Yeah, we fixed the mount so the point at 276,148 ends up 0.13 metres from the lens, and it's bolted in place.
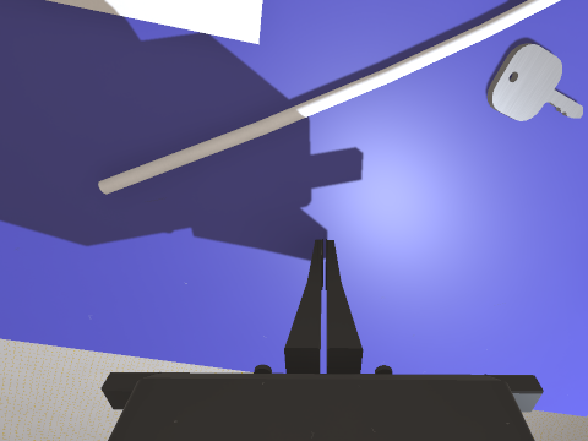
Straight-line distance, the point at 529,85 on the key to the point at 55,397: 1.43 metres.
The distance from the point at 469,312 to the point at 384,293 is 0.06 metres.
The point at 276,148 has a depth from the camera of 0.13 metres.
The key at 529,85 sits 0.12 metres from the camera.
